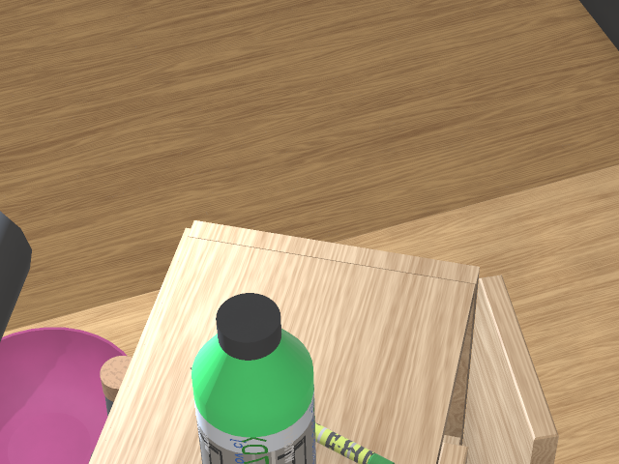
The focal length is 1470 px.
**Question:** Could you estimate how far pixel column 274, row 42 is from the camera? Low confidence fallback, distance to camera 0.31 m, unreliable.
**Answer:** Somewhere near 2.961 m.

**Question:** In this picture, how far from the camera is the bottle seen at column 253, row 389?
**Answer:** It's 0.682 m away.

